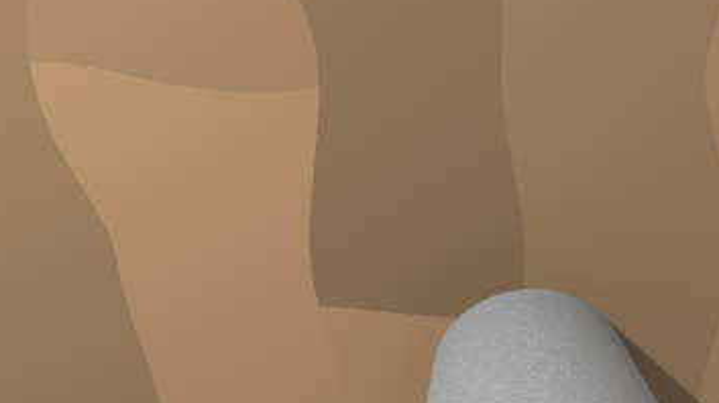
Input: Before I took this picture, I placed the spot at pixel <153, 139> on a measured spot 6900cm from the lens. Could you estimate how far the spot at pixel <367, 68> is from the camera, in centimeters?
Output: 28.7cm
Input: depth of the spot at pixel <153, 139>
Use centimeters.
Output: It looks closer to 29.8cm, so I'd double-check that 6900cm.
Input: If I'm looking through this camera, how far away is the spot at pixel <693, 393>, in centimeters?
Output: 32.9cm
